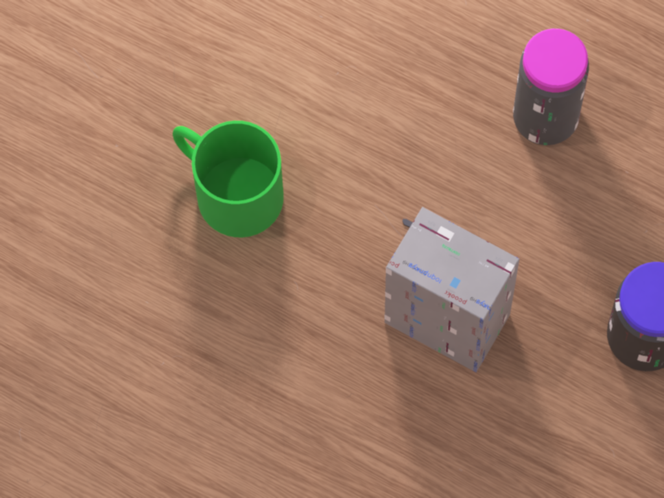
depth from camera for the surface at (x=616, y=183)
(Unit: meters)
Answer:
2.68 meters
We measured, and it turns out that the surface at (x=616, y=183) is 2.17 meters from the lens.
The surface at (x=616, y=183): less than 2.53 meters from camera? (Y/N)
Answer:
Y
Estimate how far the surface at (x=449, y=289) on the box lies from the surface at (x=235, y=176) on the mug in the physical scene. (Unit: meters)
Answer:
0.25 meters
